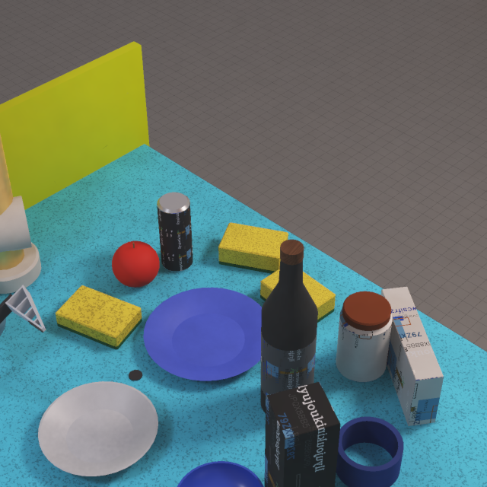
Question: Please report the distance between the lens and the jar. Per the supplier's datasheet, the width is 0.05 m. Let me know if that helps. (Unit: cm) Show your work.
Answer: Real span = 5.0 cm (as stated)
Endpoints: (338, 334), (388, 338)
Apparent span = √((388 − 338)² + (338 − 334)²) = 50 px
Focal length ≈ 990 px
Distance from the camera = focal length × real span / apparent span = 990 × 5.0 / 50 = 99.0 cm
